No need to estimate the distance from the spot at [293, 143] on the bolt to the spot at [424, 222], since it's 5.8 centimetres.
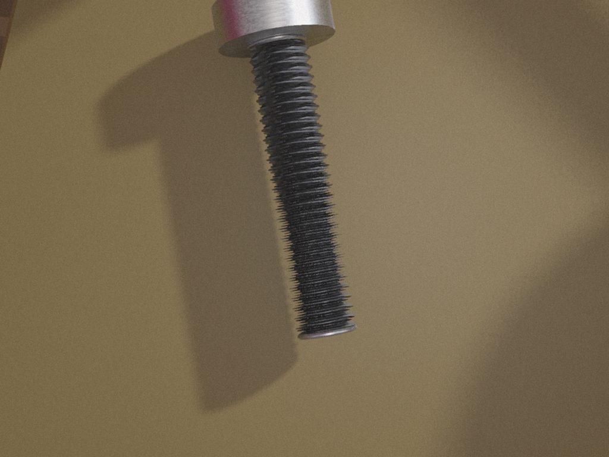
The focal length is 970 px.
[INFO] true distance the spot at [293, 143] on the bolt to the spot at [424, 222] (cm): 5.8
